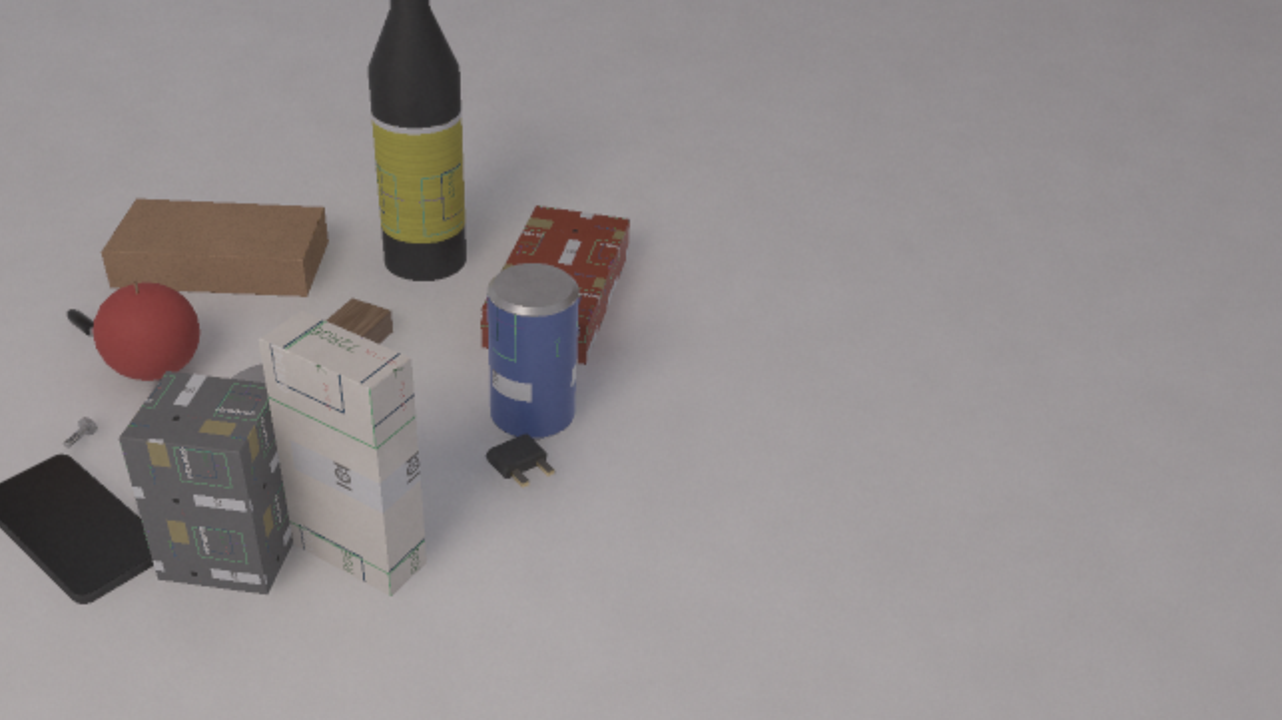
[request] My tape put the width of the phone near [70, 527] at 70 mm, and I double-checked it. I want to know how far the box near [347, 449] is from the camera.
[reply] approximately 720 mm
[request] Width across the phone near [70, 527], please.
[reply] 70 mm
